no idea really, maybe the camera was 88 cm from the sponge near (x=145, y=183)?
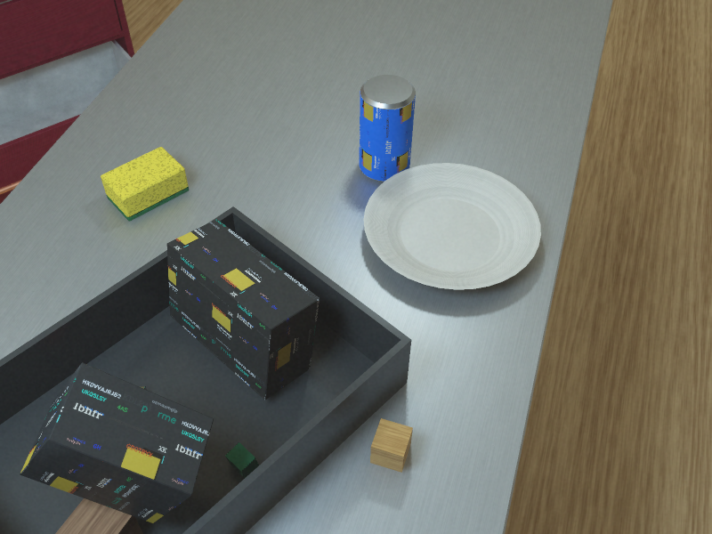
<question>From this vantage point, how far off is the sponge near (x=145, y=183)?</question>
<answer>Depth: 93.6 cm.</answer>
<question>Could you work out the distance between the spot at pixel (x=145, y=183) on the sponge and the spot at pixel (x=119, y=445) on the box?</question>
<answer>Roughly 42.4 cm.</answer>
